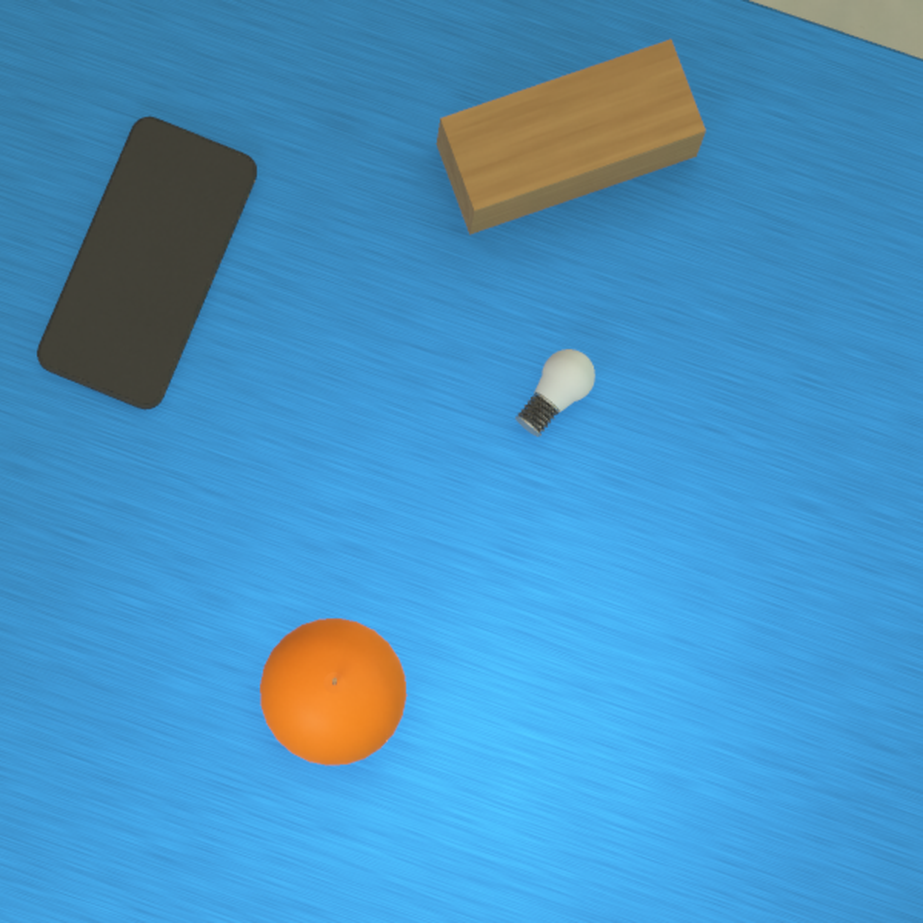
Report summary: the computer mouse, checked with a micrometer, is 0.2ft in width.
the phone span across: 0.2ft
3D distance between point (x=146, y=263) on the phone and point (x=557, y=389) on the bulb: 0.7ft
